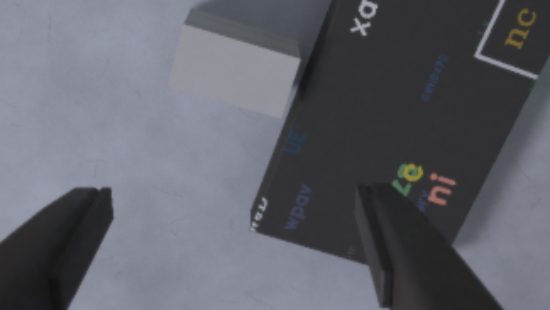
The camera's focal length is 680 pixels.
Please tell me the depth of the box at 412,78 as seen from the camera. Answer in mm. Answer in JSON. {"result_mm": 285}
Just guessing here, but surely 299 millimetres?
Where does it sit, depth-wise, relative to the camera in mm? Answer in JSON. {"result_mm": 285}
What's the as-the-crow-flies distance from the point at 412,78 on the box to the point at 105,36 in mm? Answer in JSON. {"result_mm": 133}
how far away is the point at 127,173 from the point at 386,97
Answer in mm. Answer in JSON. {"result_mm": 126}
